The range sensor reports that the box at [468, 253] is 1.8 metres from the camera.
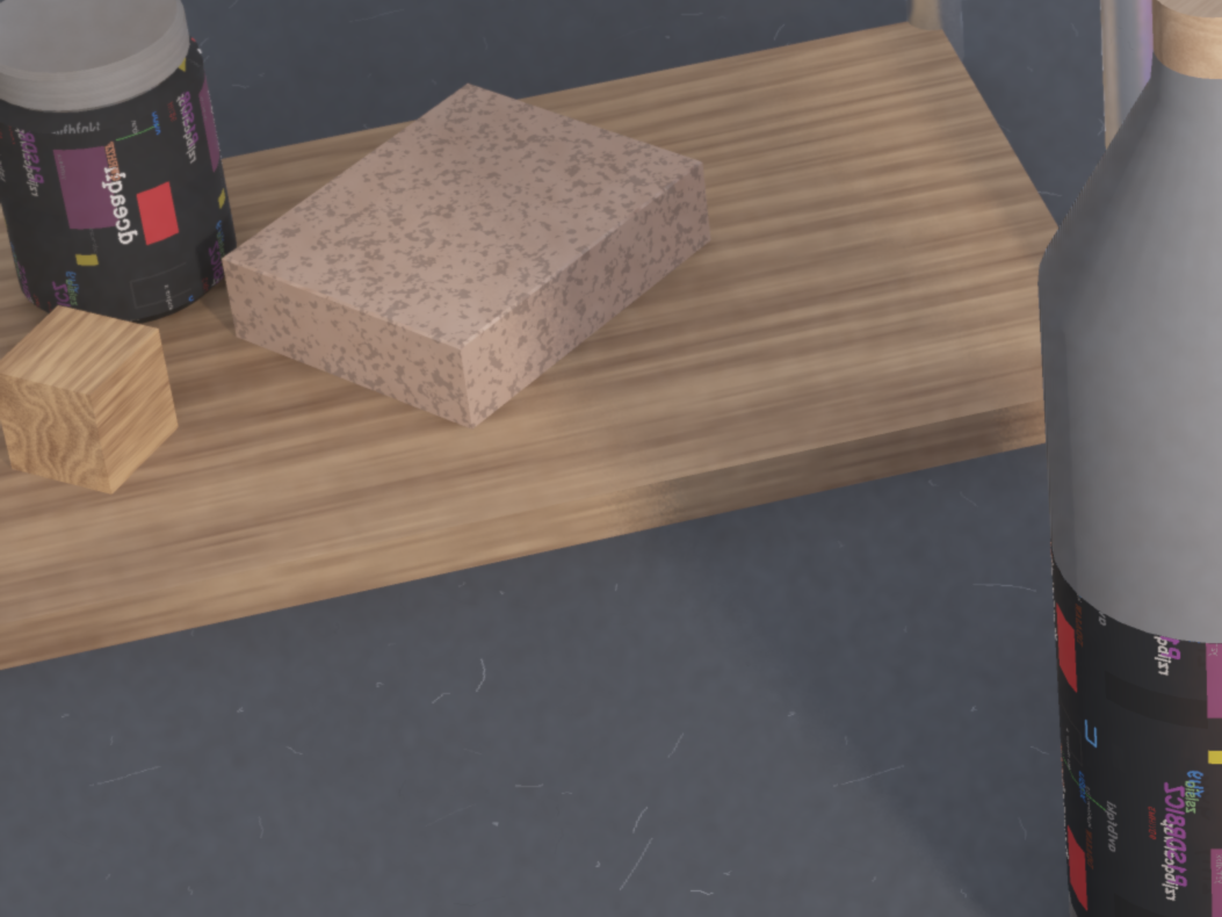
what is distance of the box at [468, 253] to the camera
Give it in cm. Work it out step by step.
Depth: about 180.0 cm (as stated)
Answer: 180.0 cm
